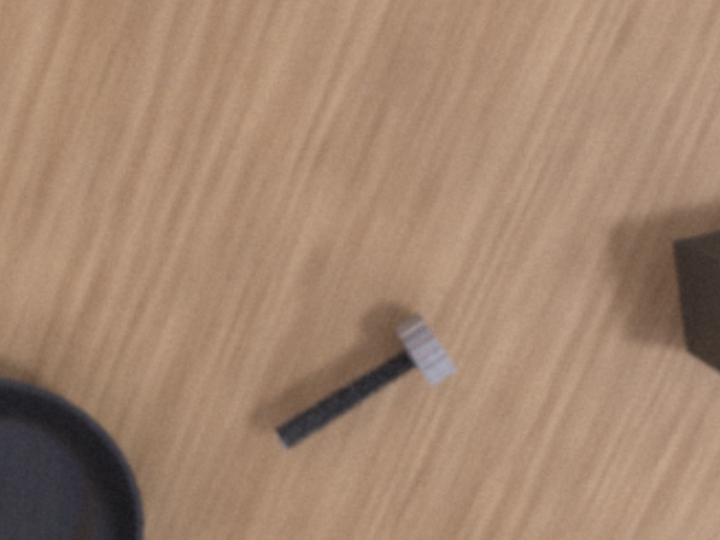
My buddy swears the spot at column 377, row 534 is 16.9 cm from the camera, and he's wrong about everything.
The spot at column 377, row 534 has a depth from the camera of 44.1 cm.
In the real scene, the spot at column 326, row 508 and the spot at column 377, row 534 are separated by 2.6 cm, point to point.
